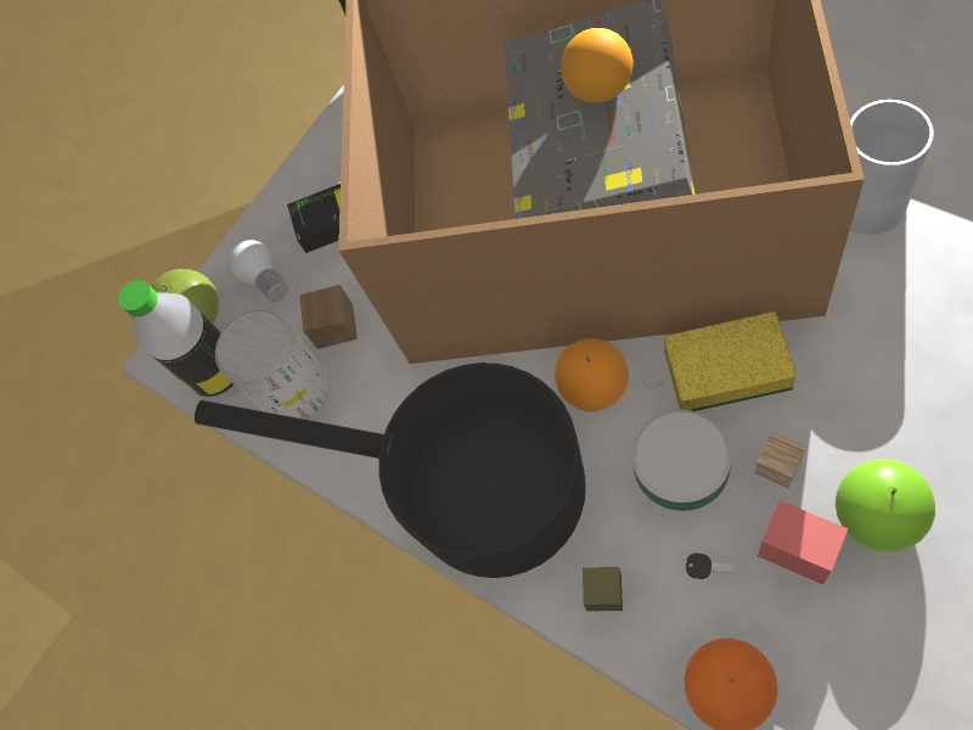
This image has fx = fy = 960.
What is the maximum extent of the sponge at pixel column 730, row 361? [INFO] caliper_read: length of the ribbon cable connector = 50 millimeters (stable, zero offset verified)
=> Somewhere around 105 millimeters.
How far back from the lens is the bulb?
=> Depth: 995 millimeters.
